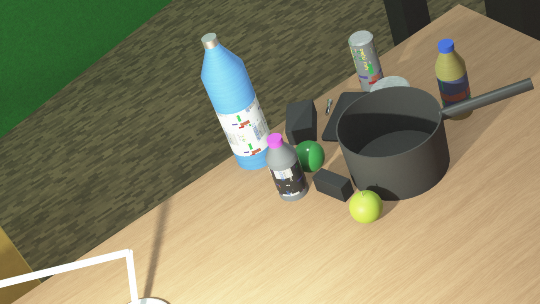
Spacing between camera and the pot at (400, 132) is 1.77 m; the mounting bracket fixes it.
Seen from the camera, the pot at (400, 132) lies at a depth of 1.77 m.
